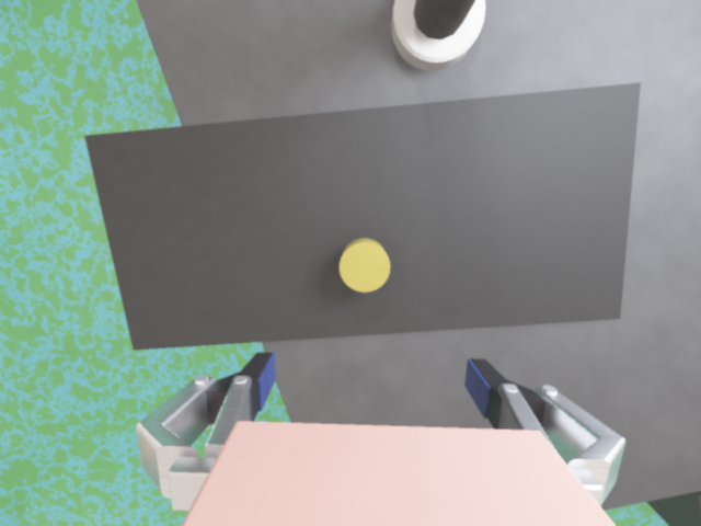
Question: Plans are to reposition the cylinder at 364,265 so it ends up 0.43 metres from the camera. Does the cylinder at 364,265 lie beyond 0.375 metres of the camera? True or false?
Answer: False.

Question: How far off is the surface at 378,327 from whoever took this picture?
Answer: Around 0.379 metres.

